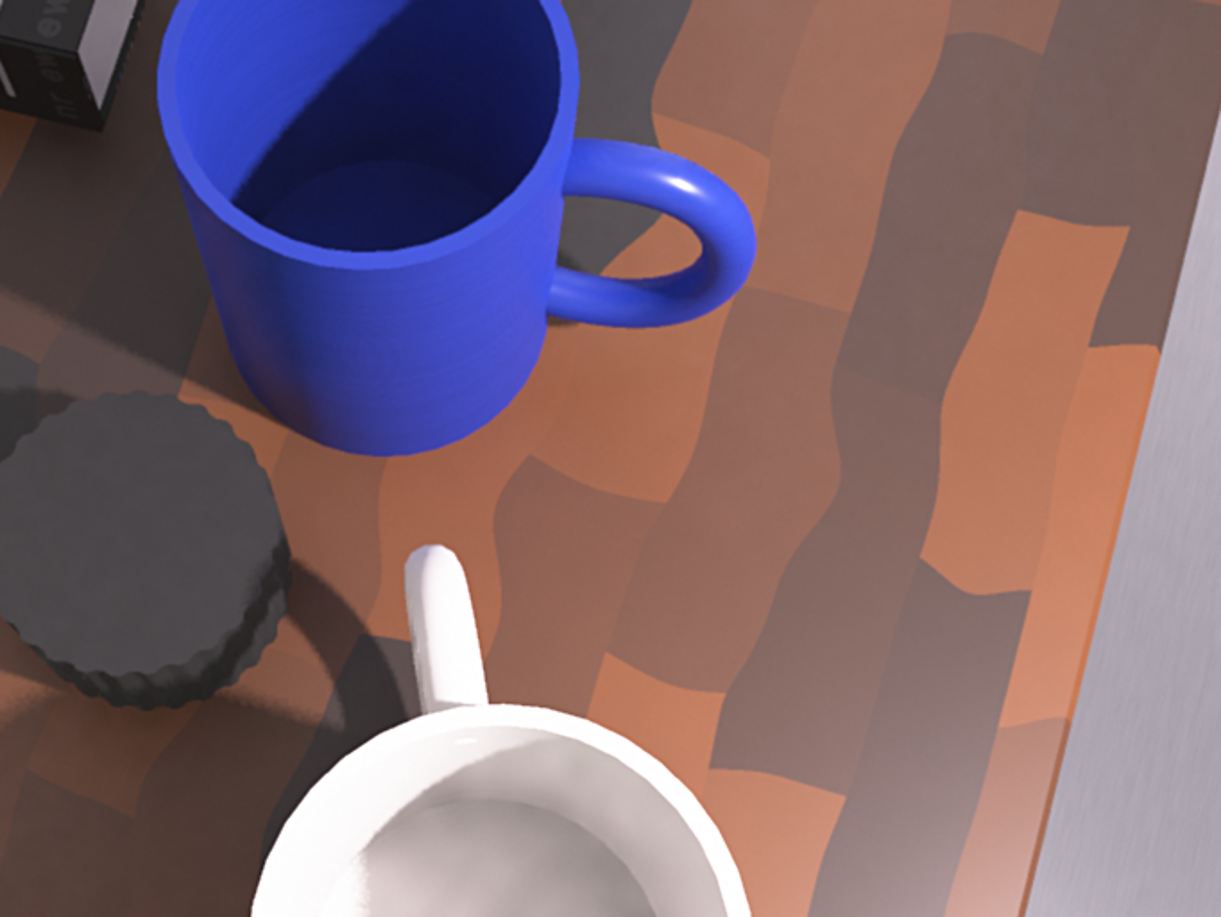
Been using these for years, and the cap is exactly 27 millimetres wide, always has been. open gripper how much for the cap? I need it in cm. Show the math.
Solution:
Actual size = 2.7 cm (as stated)
So the width is 2.7 cm.
